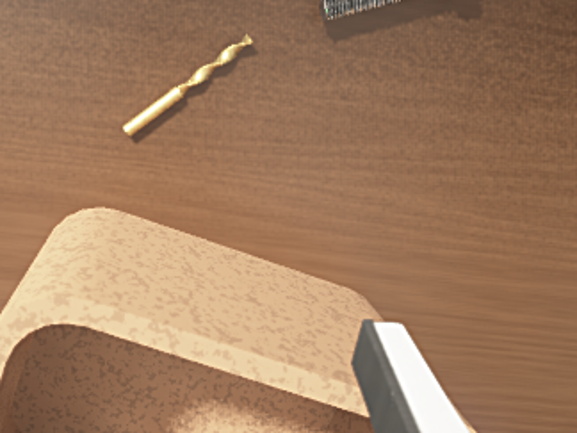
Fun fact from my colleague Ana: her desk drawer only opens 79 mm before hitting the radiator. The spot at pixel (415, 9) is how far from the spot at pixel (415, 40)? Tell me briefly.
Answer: 11 mm or so.
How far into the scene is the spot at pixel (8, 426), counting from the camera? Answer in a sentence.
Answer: The depth is 206 mm.
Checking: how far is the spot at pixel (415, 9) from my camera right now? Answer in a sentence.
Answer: The depth is 204 mm.
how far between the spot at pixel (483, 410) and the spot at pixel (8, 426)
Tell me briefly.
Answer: 202 mm or so.
